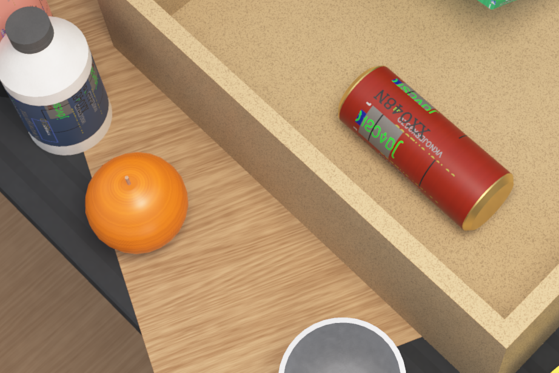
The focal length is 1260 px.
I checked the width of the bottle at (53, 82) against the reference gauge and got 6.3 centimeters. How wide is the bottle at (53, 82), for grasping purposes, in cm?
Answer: 6.3 centimeters wide.
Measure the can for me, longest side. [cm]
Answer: 14 centimeters end to end.
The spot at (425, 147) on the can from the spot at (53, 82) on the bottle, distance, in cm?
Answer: Straight line: 26.4 centimeters.
